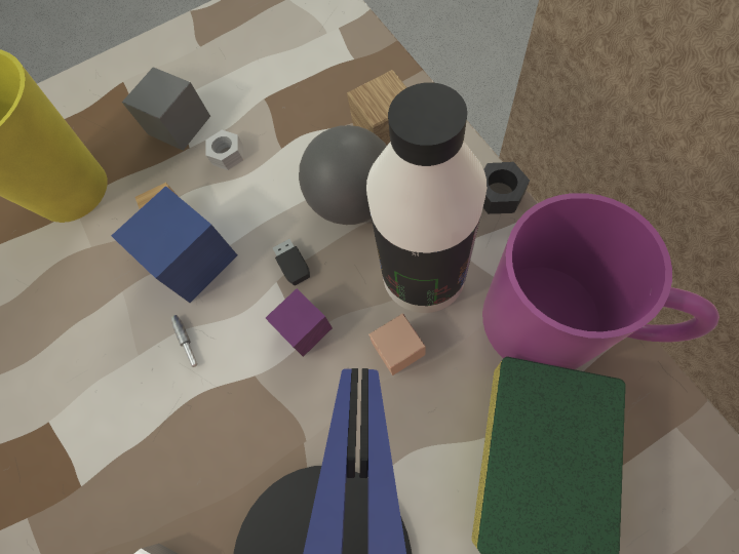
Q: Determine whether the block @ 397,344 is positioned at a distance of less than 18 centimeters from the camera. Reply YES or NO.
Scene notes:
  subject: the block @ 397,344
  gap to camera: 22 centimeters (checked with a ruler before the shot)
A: NO
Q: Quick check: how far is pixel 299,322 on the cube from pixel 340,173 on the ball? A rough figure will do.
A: 7 centimeters
